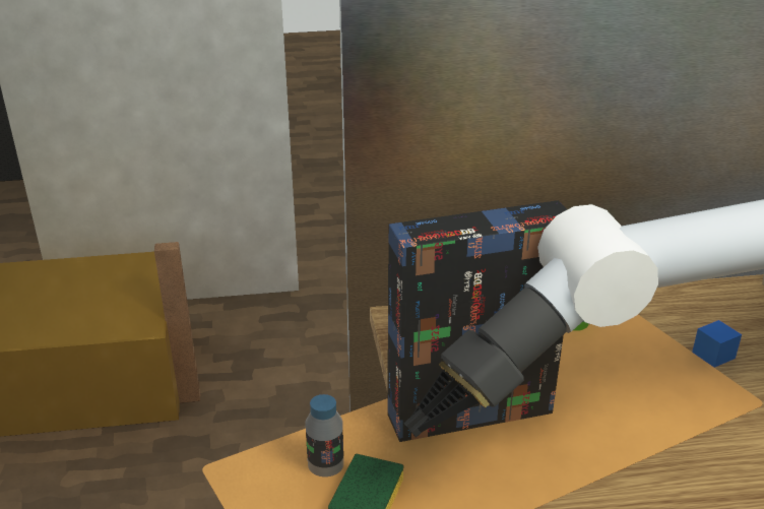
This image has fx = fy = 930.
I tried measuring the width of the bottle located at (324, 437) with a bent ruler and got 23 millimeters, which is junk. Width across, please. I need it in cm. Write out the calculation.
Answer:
Distance ~ 106.9 cm
Endpoints: (306, 435), (342, 434)
Apparent size = sqrt((342 - 306)**2 + (435 - 434)**2) = 36 px
Actual size = distance * apparent size / focal length = 106.9 * 36 / 930 = 4.1 cm
